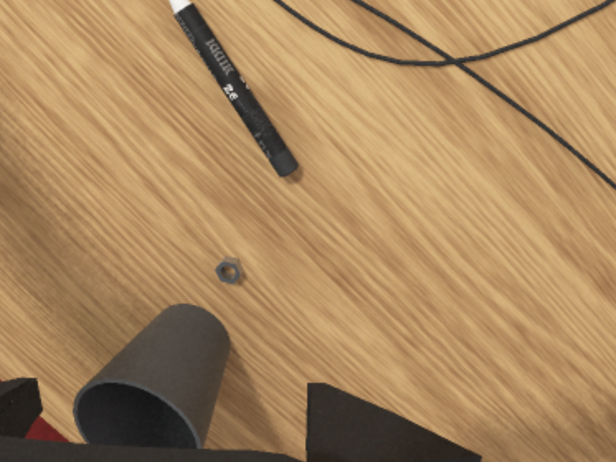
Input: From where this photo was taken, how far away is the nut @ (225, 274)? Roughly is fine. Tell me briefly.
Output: Estimated at 0.42 m.
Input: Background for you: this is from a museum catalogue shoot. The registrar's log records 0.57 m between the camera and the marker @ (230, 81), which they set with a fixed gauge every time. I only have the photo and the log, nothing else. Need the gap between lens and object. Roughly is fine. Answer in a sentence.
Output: The depth is 0.57 m.
